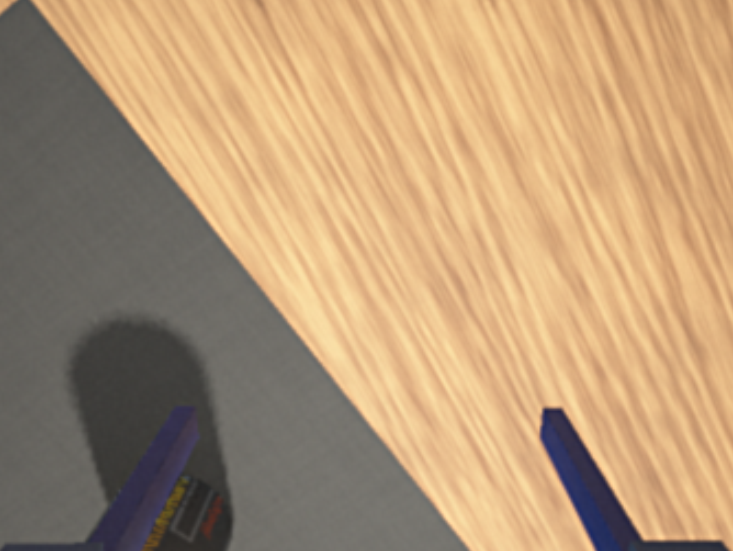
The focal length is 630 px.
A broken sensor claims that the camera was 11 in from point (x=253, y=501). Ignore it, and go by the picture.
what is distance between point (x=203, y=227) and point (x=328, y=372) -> The distance is about 3.6 in.
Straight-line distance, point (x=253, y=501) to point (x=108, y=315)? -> Roughly 4.9 in in a straight line.
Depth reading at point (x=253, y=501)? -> Depth: 13.2 in.
